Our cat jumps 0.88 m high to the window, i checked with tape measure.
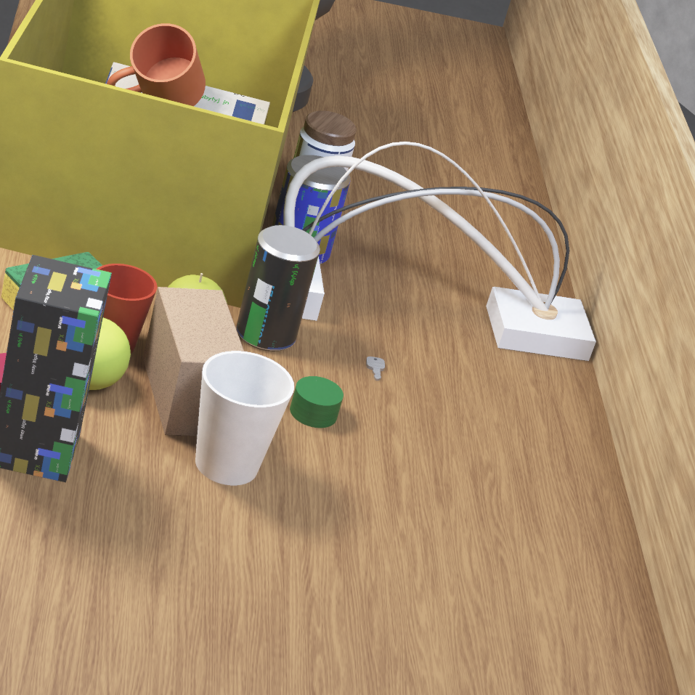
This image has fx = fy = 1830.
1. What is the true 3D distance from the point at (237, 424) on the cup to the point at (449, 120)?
0.94 m
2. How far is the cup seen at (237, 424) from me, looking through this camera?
1.69 m
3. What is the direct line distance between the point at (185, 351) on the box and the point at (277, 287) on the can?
0.18 m
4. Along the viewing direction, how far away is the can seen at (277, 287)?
1.9 m
